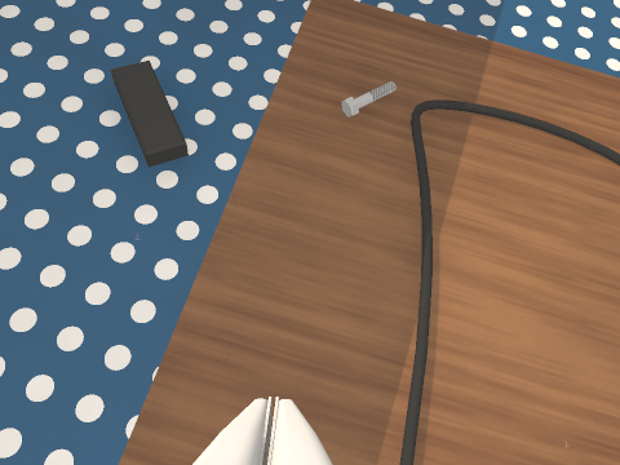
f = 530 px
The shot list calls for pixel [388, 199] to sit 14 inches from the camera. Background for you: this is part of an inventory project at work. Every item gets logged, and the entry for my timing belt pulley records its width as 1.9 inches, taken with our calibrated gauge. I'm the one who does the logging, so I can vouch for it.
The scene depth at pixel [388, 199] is 10.4 inches.
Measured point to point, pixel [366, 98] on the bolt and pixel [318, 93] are 1.1 inches apart.
